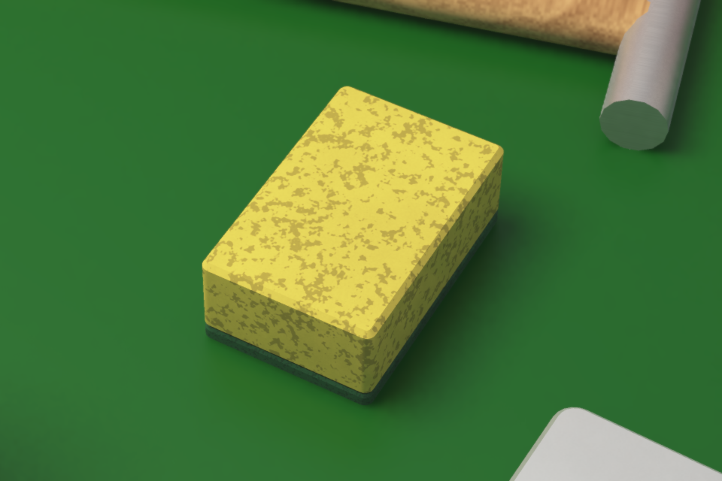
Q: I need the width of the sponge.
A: That'd be about 7.7 cm.
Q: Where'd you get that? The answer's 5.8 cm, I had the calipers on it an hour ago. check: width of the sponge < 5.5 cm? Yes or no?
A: no
